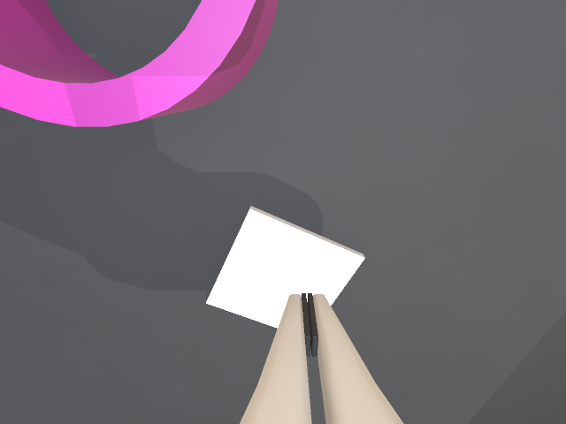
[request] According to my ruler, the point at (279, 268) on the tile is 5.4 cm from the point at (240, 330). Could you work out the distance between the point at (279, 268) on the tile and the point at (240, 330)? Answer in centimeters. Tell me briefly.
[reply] I'll go with the given 5.4 centimeters.
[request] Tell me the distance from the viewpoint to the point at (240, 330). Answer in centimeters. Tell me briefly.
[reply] The depth is 16.3 centimeters.
